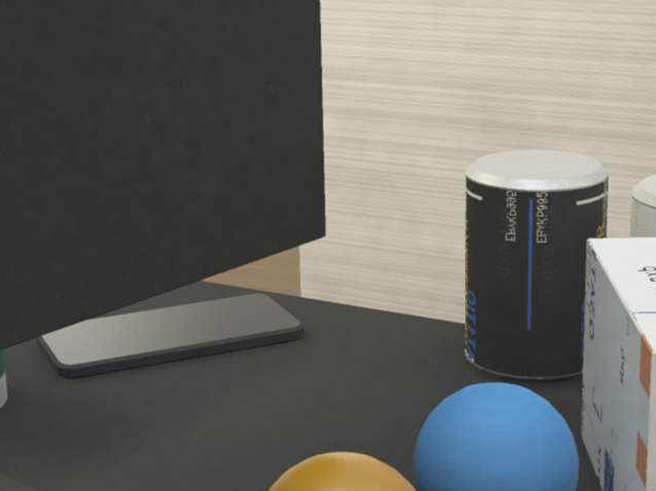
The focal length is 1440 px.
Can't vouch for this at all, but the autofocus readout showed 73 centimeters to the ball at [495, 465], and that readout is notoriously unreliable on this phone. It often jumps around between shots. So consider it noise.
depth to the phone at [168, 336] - 81.6 centimeters.
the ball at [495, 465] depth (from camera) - 56 centimeters.
